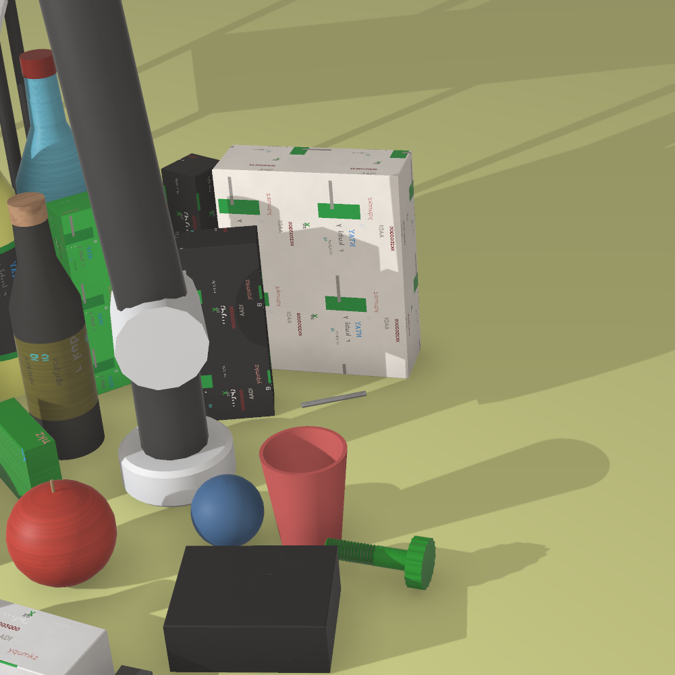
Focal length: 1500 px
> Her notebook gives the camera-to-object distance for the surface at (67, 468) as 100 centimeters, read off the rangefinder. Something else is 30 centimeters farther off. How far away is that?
130 centimeters
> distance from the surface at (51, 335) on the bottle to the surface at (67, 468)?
9.6 centimeters
